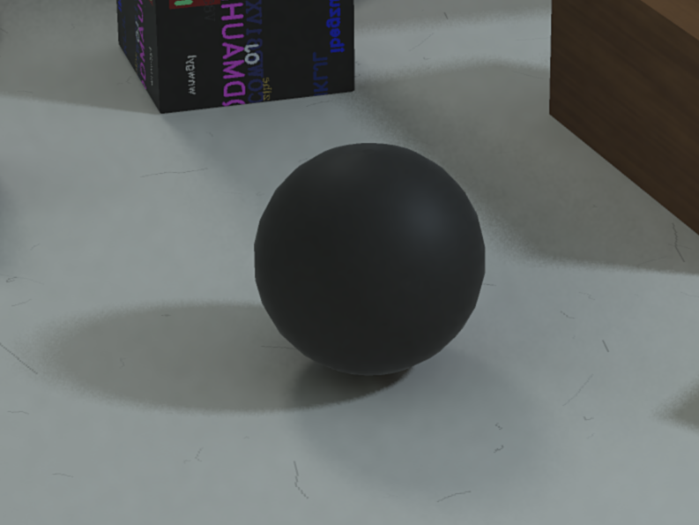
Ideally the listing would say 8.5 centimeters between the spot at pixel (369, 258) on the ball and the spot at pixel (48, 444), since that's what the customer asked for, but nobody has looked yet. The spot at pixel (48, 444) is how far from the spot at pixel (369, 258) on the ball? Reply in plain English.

~10.3 centimeters

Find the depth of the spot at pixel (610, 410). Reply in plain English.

Estimated at 81.5 centimeters.

